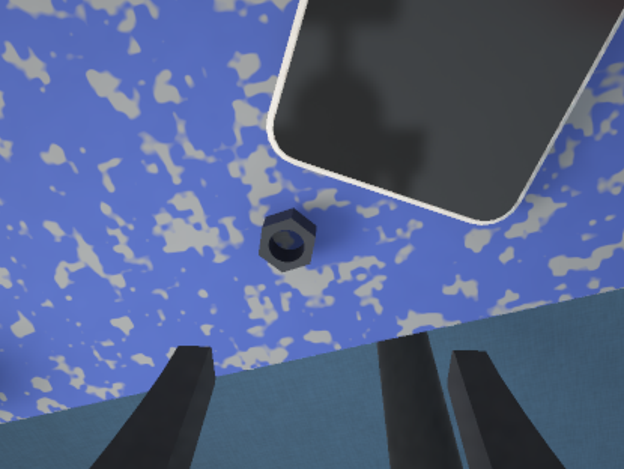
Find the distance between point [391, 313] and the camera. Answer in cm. 16.7
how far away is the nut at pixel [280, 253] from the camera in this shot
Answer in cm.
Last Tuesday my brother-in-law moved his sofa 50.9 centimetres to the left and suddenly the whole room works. 15.5
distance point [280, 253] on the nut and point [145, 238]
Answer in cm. 4.4
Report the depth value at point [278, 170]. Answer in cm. 14.8
